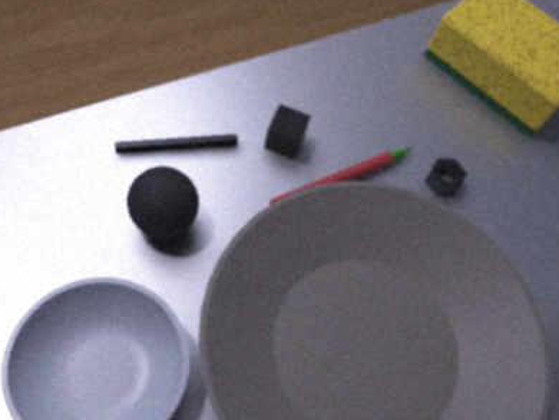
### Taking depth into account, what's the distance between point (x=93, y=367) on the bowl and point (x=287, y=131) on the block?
16 cm

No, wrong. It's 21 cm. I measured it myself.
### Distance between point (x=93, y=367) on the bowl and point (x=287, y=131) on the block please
21 cm

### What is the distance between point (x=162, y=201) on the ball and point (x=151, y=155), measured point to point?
7.9 cm

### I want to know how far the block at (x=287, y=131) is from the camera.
42.9 cm

